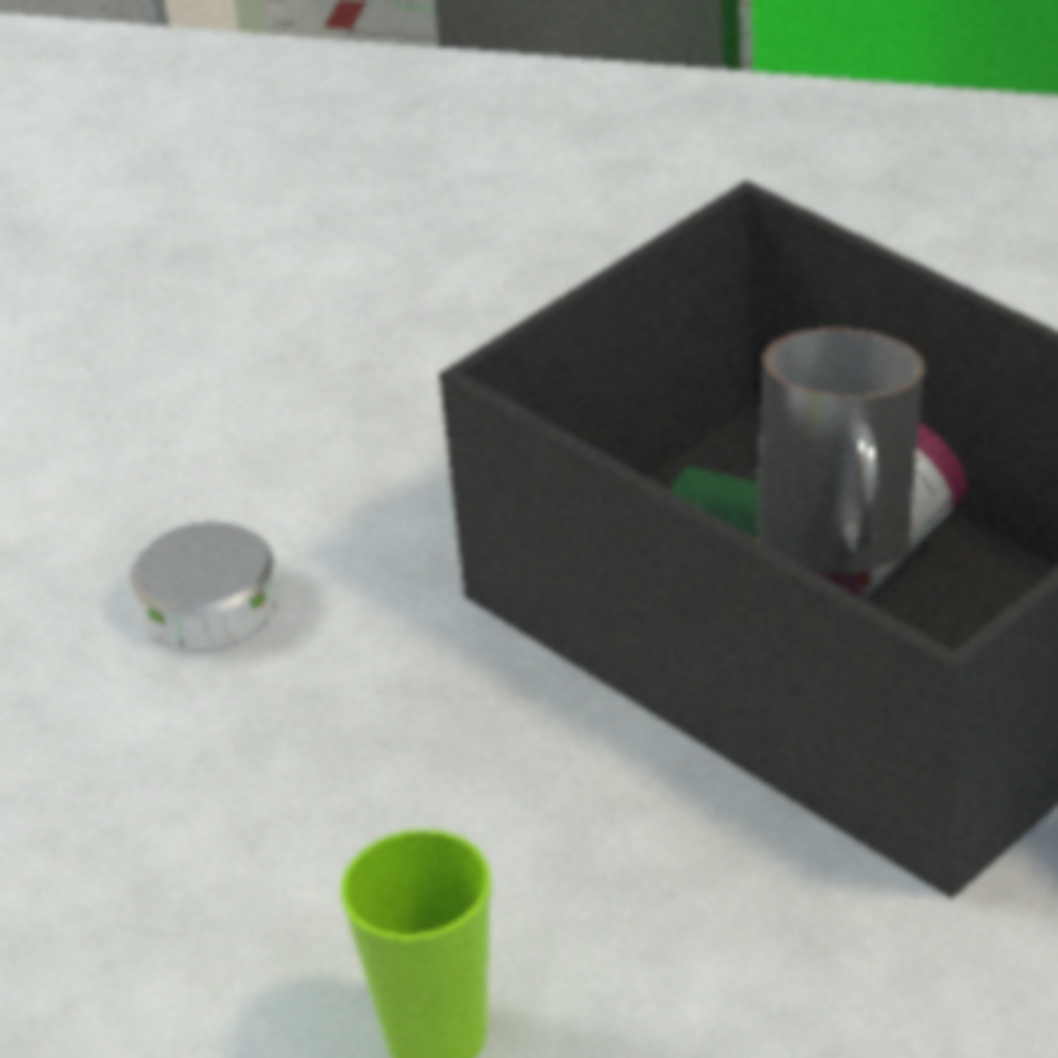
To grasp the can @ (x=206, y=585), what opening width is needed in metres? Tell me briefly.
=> 0.09 metres or so.
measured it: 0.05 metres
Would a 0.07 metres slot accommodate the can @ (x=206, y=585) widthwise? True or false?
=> true
